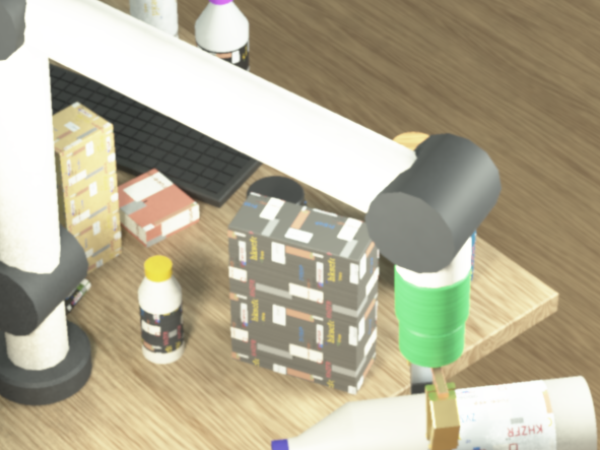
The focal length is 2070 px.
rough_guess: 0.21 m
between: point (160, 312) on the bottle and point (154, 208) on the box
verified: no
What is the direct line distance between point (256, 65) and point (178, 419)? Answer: approx 1.78 m
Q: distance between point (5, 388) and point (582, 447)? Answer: That's roughly 0.64 m.
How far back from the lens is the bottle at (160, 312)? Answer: About 2.26 m from the camera.
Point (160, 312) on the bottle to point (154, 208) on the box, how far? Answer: roughly 0.24 m
